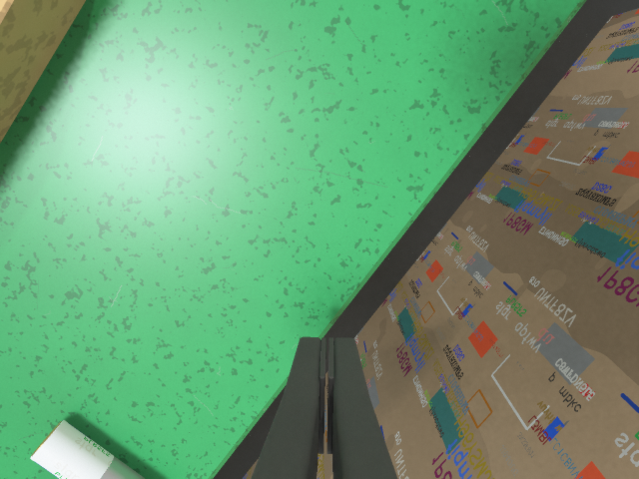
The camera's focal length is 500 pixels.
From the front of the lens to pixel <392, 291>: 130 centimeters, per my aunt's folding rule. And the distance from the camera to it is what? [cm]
130 centimeters
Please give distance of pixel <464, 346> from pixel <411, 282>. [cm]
approximately 38.4 centimeters
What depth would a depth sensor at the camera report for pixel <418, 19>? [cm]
approximately 18.2 centimeters
